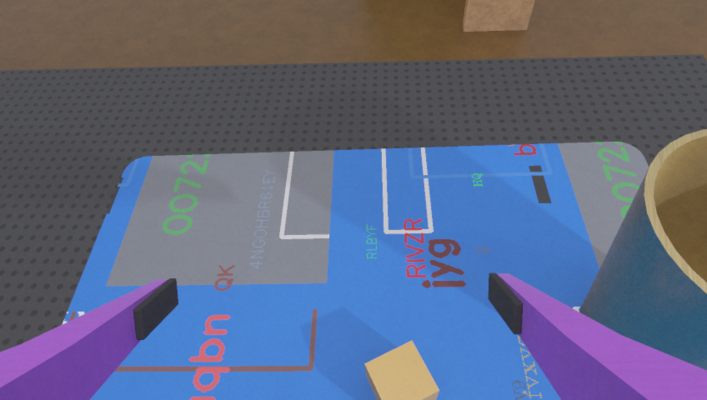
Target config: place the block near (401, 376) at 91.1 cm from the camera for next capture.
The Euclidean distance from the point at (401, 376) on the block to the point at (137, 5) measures 199.2 cm.
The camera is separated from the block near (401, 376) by 20.7 cm.
